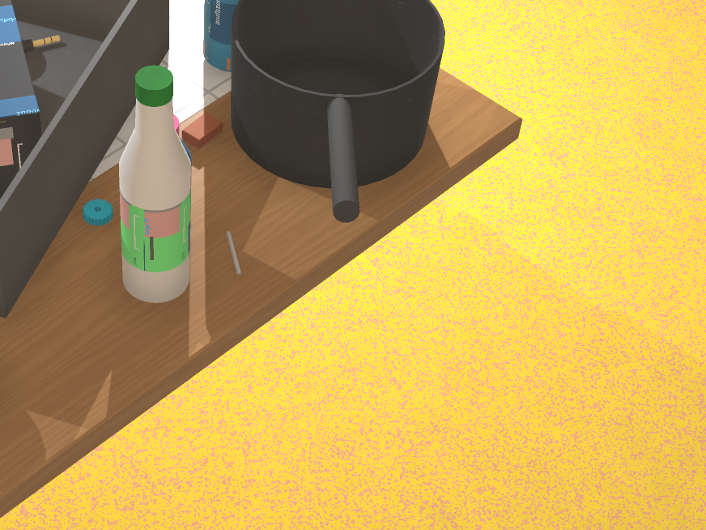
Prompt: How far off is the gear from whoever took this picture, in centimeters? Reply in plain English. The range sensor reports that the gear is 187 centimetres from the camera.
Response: Based on your figure, 187 centimetres.

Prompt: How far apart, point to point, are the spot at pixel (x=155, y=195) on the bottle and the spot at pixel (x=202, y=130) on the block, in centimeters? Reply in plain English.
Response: I get 34 centimetres.

